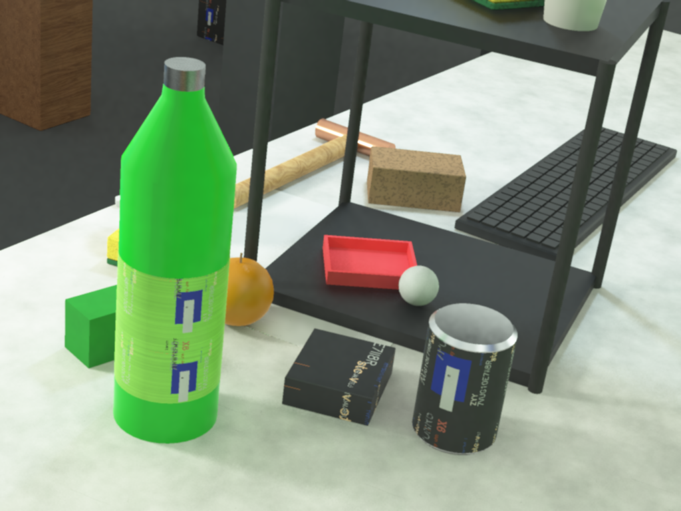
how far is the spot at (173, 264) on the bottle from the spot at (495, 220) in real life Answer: 58 cm
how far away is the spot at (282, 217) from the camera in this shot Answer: 140 cm
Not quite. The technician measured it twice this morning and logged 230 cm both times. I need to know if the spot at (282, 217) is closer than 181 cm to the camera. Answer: No
